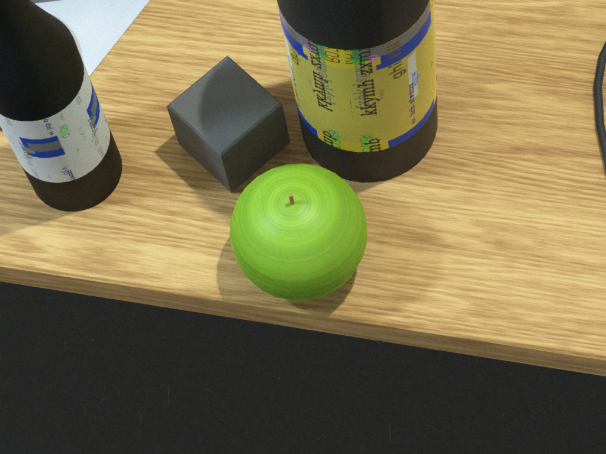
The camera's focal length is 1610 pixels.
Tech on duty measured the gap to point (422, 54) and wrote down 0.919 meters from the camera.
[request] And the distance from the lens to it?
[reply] 0.919 meters
